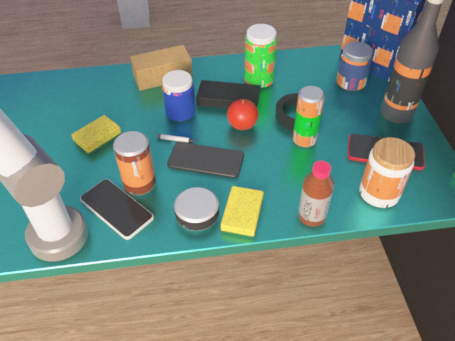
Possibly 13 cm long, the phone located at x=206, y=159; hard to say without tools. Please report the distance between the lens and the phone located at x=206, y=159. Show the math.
Real span ≈ 15.4 cm
Endpoints: (171, 154), (241, 165)
Span in pixels = sqrt((241 - 171)^2 + (165 - 154)^2) = 71 px
Focal length ≈ 480 px
Depth = focal length * real span / span in pixels = 480 * 15.4 / 71 = 104.1 cm
